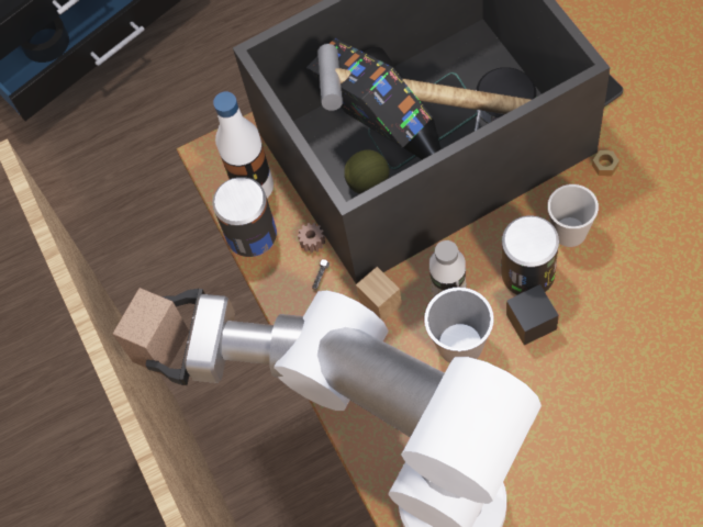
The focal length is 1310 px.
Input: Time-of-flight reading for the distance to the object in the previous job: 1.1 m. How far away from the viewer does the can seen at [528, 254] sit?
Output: 1.71 m
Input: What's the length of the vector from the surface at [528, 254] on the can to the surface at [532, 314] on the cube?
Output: 0.08 m
